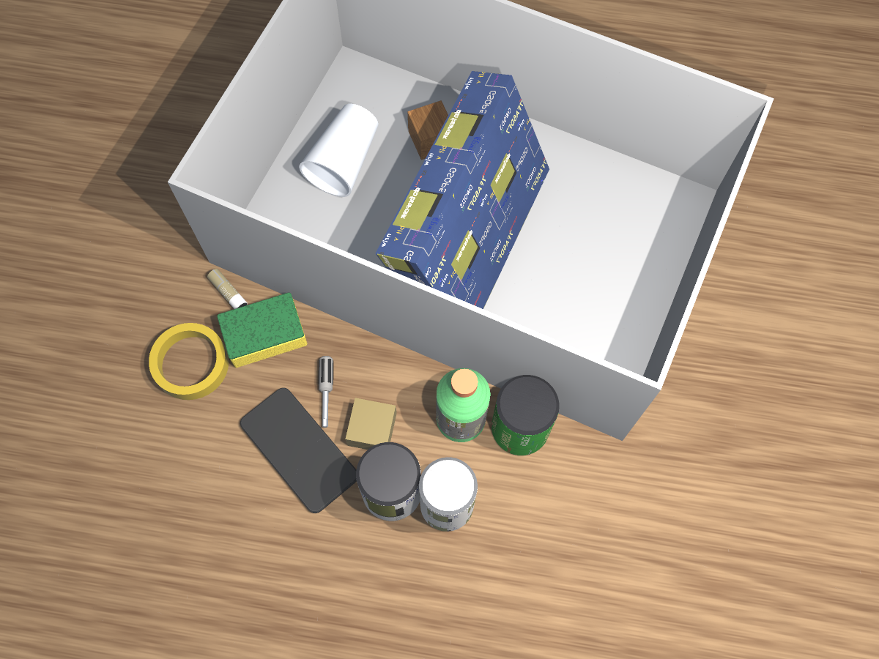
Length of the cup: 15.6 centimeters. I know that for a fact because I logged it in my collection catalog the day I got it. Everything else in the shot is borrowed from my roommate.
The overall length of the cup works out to 15.6 centimeters.
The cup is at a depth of 156.9 centimeters.
